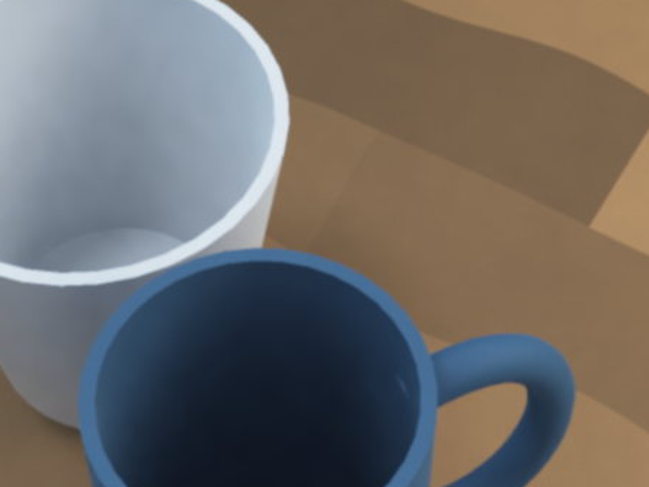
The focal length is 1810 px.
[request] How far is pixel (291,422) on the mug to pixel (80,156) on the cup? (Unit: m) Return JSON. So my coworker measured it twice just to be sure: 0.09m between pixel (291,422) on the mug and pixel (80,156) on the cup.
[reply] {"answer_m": 0.09}
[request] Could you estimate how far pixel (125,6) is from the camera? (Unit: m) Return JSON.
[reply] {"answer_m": 0.38}
